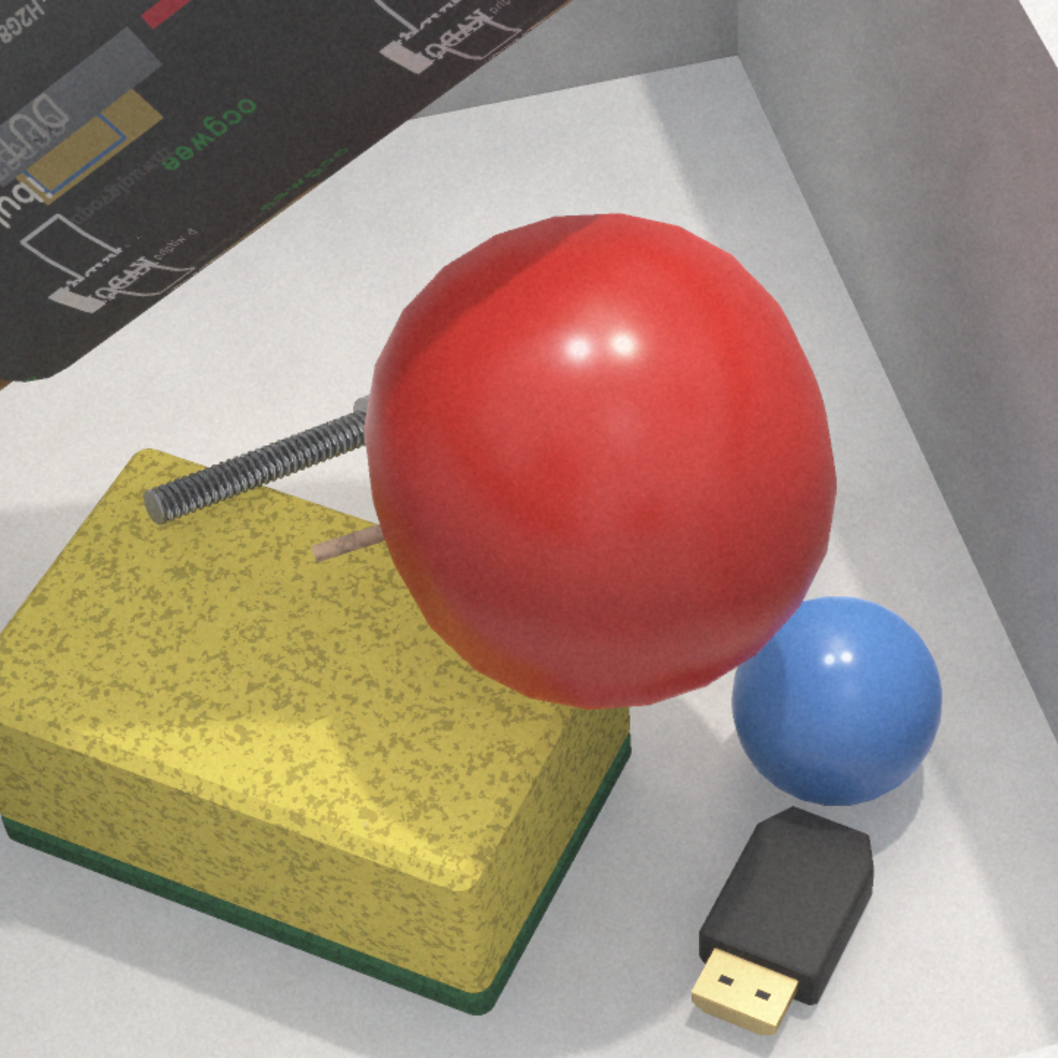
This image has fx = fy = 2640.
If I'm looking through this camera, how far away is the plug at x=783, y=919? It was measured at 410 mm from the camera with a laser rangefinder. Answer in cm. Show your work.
Depth = 41.0 cm (your figure)
So the depth is 41.0 cm.
